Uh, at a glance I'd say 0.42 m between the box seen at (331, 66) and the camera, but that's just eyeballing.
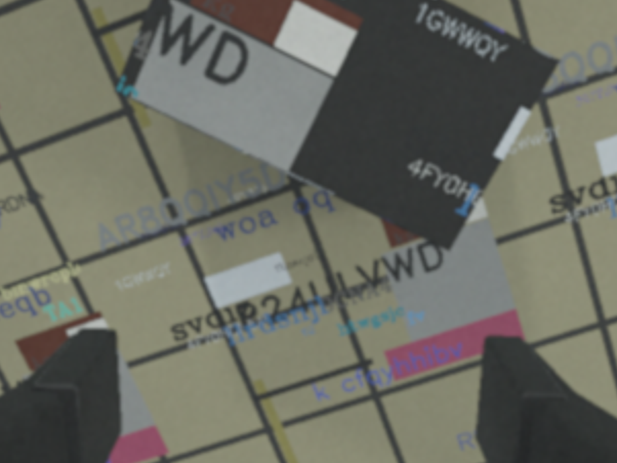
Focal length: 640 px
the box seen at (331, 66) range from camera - 0.186 m
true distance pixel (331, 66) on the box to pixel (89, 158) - 0.128 m
